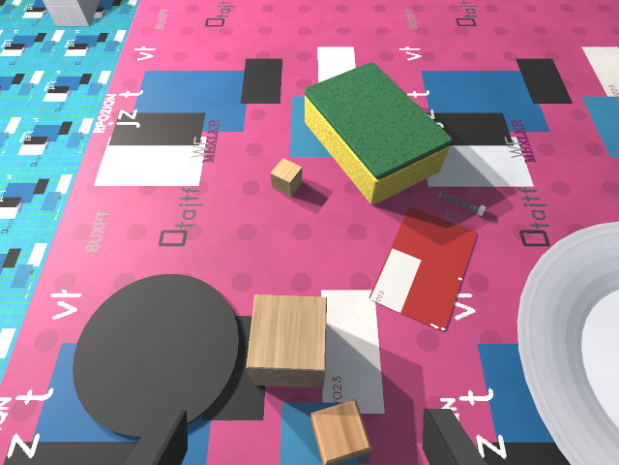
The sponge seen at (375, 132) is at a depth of 32.7 cm.
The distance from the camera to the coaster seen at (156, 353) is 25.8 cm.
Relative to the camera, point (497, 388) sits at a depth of 25.1 cm.
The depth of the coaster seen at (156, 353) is 25.8 cm.
